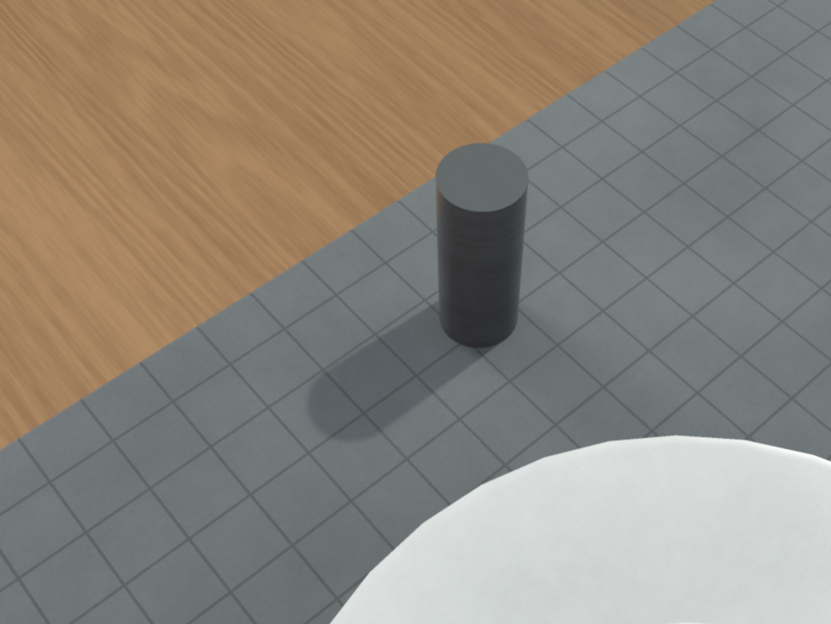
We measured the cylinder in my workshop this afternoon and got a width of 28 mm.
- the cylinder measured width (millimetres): 28
